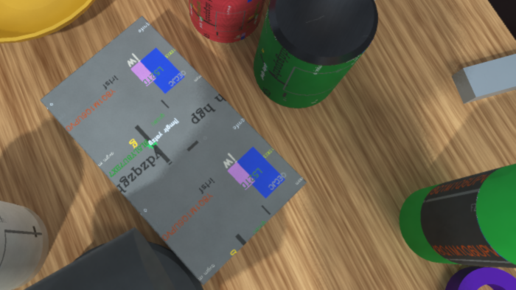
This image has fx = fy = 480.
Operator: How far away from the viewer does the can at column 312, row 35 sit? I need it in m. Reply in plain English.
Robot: The range from the camera to the can at column 312, row 35 is 0.32 m.
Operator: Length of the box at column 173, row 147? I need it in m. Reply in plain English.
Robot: The true length of the box at column 173, row 147, not its pixel size, is 0.18 m.
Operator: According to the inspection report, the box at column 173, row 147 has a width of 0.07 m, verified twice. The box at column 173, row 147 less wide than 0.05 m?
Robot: No.
